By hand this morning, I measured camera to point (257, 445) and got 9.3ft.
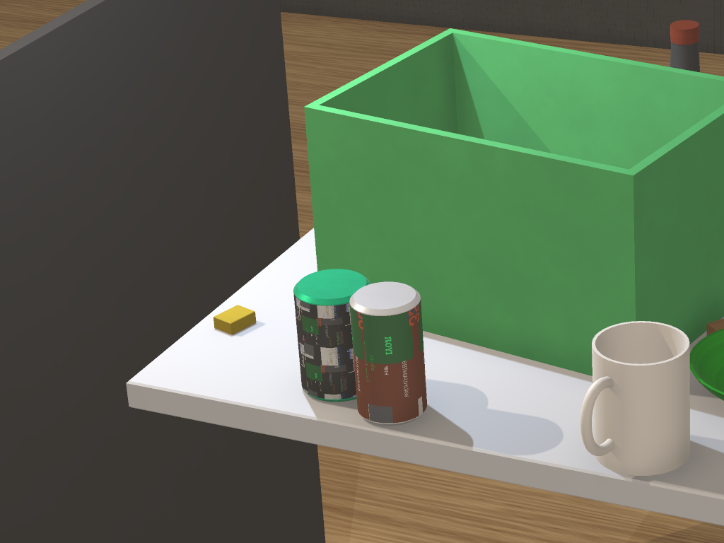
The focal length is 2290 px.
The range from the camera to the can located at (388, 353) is 6.4ft.
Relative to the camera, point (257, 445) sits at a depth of 9.3ft.
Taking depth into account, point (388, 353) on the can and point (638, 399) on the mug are 0.7ft apart.
